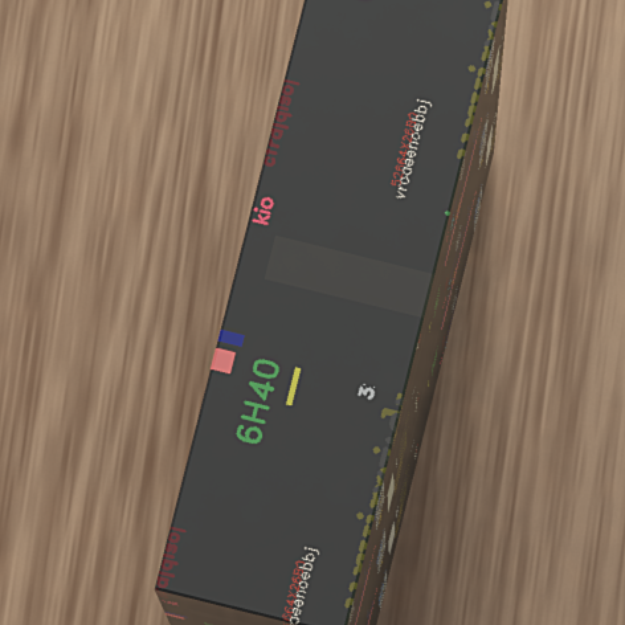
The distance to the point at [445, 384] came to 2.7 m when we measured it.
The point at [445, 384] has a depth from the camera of 2.7 m.
